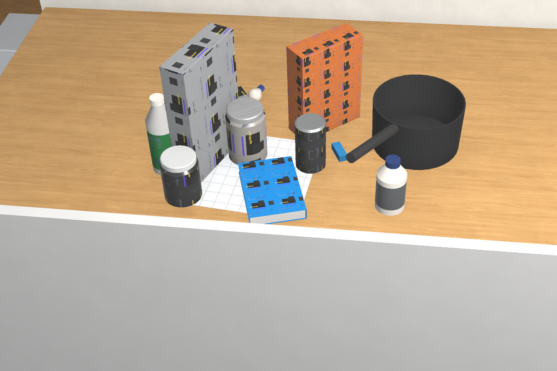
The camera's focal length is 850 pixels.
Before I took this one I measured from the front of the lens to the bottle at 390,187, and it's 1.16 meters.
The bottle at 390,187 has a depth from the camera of 1.16 meters.
